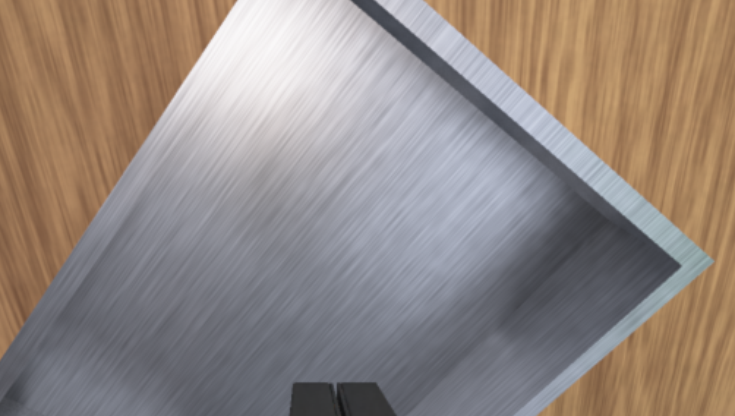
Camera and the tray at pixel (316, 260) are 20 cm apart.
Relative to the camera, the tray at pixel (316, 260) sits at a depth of 20 cm.
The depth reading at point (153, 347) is 20 cm.
